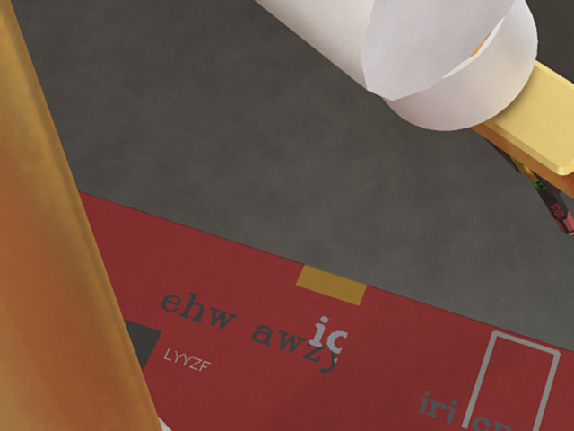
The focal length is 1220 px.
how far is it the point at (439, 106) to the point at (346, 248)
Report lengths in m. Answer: Around 1.309m.
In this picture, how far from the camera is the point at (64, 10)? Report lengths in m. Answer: About 2.038m from the camera.
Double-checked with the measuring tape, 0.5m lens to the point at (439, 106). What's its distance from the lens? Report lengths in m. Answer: From what you told me, 0.5m.
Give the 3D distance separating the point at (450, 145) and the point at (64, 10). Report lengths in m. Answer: I get 0.728m.
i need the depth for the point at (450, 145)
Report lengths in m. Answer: The camera is 2.005m from the point at (450, 145).
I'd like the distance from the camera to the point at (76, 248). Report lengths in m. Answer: Depth: 0.332m.
